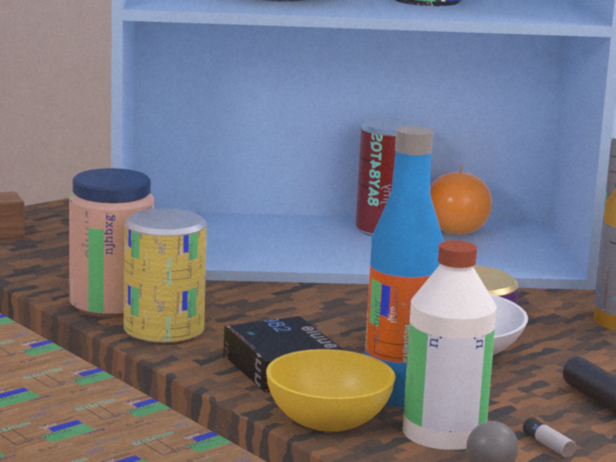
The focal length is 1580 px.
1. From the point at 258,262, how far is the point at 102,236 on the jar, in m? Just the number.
0.22
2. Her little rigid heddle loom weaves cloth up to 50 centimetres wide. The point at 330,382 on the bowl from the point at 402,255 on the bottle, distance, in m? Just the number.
0.13
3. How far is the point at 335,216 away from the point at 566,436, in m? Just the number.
0.59
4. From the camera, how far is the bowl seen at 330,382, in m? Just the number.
1.32
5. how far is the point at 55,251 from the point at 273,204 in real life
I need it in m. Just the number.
0.27
